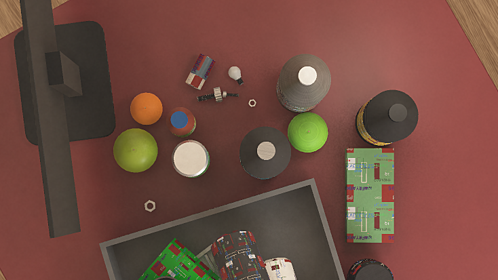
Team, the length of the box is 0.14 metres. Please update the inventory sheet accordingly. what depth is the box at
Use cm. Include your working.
Physical size: about 14.0 cm (from the question)
Opposite edges: (369, 148), (369, 242)
Apparent size = 242 - 148 = 94 px
Focal length: about 1350 px
Distance = focal length * physical size / apparent size = 1350 * 14.0 / 94 = 201.1 cm
